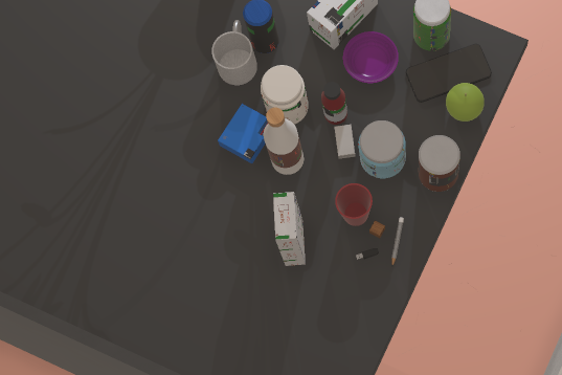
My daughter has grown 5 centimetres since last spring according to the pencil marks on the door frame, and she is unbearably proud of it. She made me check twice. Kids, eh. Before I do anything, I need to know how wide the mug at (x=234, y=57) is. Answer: about 7 centimetres
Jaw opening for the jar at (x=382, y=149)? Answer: about 8 centimetres
